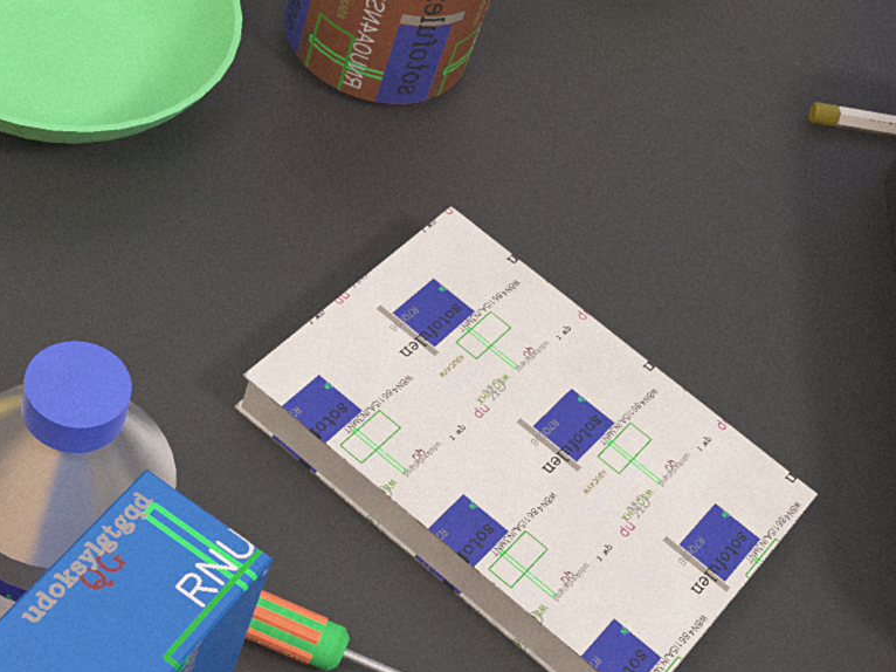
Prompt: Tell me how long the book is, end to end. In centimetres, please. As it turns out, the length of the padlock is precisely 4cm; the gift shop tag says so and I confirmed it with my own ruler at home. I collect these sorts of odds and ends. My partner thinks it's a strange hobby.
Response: 19.5cm

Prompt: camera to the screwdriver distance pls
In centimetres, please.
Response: 64.3cm

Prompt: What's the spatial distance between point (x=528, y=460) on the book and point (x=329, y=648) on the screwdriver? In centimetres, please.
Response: 11.5cm

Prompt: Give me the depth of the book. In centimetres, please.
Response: 70.6cm

